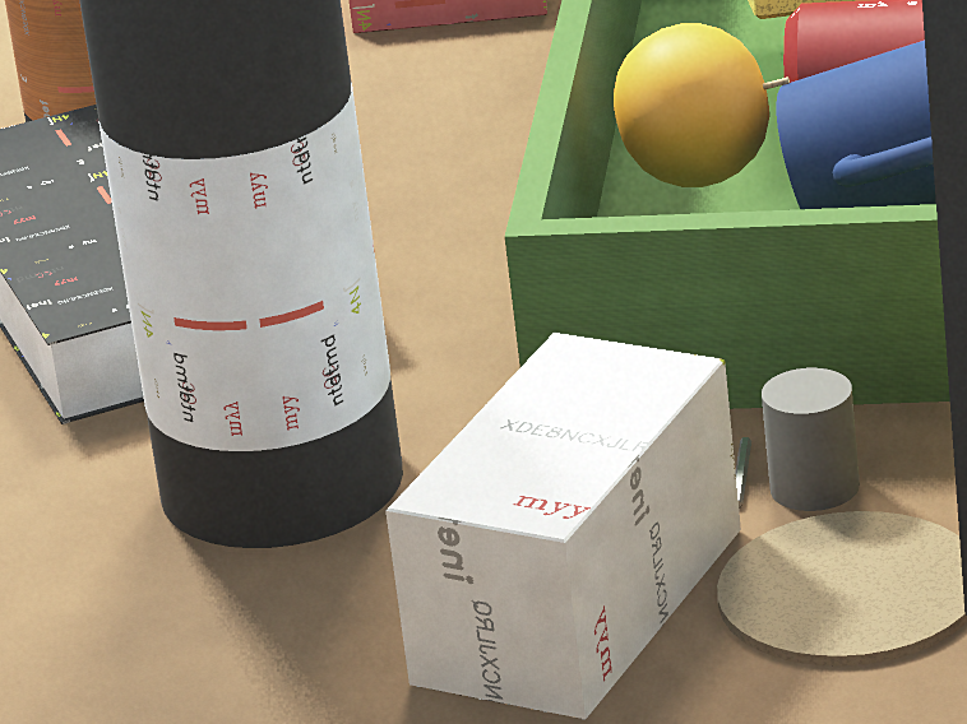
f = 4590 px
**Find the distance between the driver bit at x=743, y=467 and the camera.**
Roughly 1.63 meters.

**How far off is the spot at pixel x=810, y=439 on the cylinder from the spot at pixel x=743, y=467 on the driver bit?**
Roughly 0.05 meters.

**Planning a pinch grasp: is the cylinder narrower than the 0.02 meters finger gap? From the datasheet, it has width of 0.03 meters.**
No.

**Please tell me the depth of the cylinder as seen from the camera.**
Roughly 1.54 meters.

